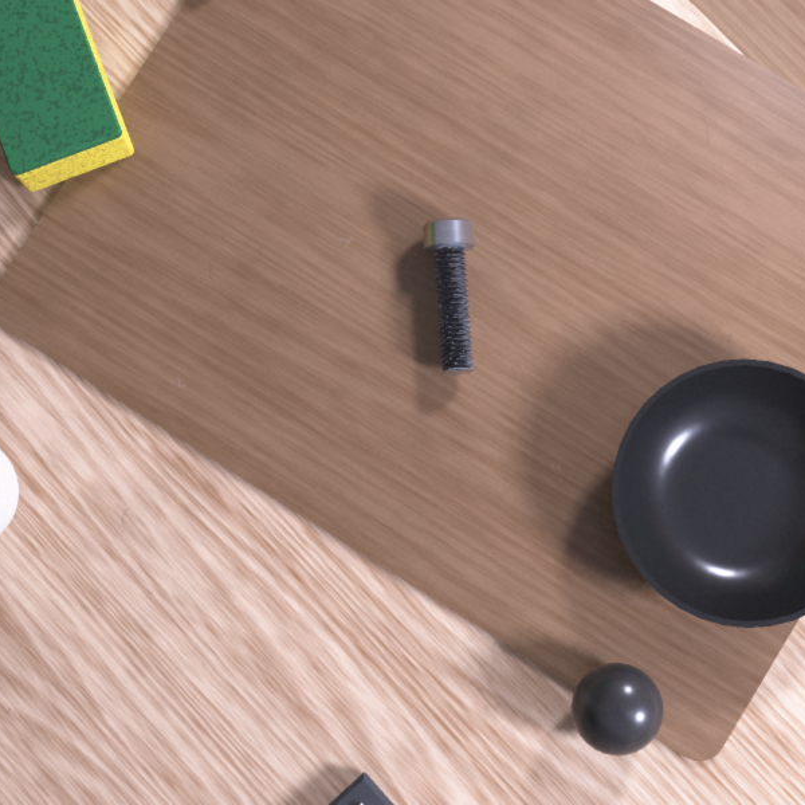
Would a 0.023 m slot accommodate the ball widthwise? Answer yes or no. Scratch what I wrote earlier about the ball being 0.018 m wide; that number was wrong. no
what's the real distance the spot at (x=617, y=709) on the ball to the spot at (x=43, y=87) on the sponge roughly 0.399 m
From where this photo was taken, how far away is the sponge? roughly 0.816 m
